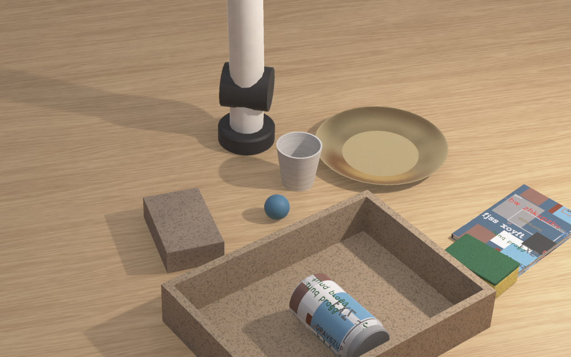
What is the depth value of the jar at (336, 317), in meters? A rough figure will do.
1.9 metres

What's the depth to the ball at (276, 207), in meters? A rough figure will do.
2.2 metres

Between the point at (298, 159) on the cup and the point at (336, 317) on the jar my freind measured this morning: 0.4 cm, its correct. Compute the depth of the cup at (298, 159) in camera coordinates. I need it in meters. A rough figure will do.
2.2 metres

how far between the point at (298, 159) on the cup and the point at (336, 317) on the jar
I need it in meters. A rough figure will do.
It looks closer to 0.4 metres, so I'd double-check that 0.4 cm.

